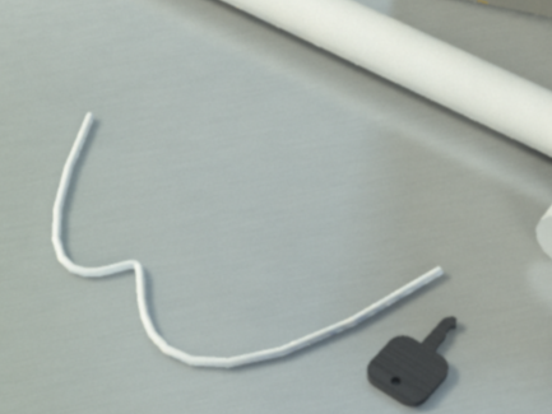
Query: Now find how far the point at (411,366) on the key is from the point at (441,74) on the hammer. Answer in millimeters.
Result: 141 mm.
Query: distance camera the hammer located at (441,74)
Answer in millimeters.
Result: 694 mm.
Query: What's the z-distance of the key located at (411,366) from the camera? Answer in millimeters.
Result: 615 mm.
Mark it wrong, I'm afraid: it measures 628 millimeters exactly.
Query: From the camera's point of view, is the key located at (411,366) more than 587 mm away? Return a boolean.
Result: True
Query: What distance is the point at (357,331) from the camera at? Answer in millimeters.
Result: 643 mm.
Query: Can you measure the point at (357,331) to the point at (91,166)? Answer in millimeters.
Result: 140 mm.
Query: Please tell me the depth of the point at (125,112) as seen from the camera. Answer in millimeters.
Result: 722 mm.
